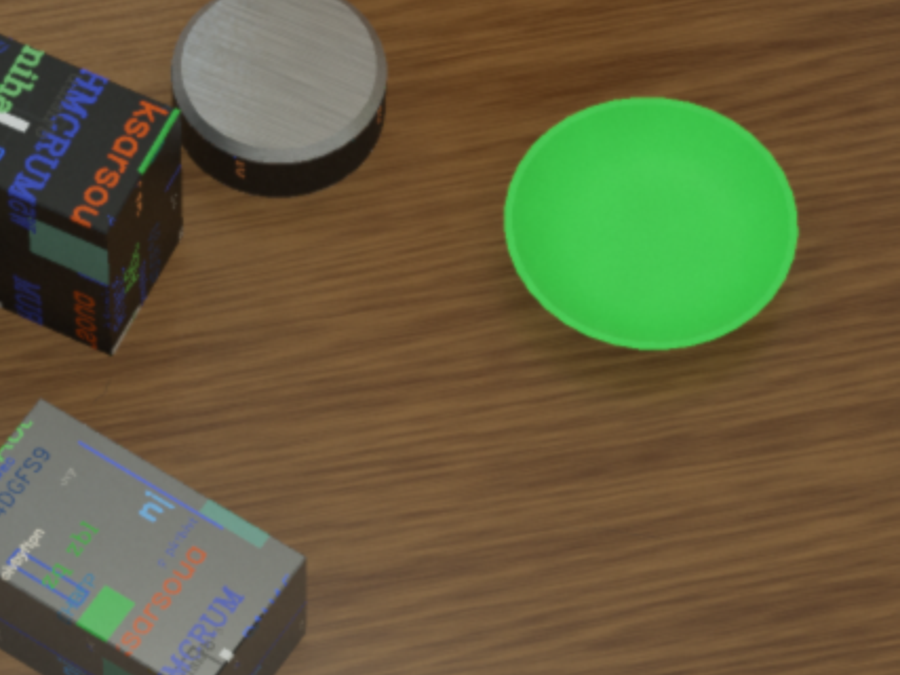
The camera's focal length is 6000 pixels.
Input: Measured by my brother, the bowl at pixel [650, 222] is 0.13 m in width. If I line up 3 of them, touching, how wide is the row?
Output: That would be 0.39 m.
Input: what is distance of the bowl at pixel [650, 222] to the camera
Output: It's 2.73 m away.
